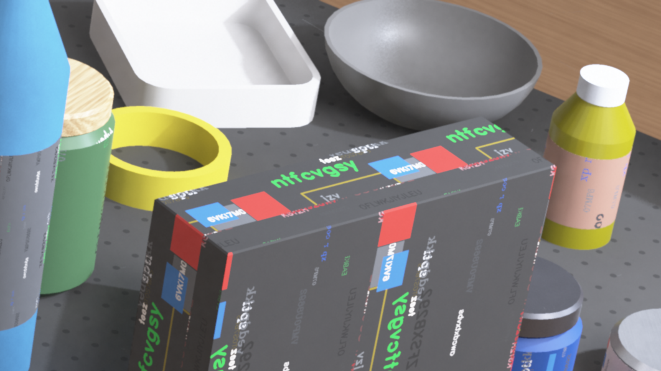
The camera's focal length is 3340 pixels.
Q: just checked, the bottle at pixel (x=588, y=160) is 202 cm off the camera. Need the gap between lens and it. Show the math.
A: Depth ≈ 202.0 cm (your figure)
There's nothing to calculate: the depth is 202.0 cm.
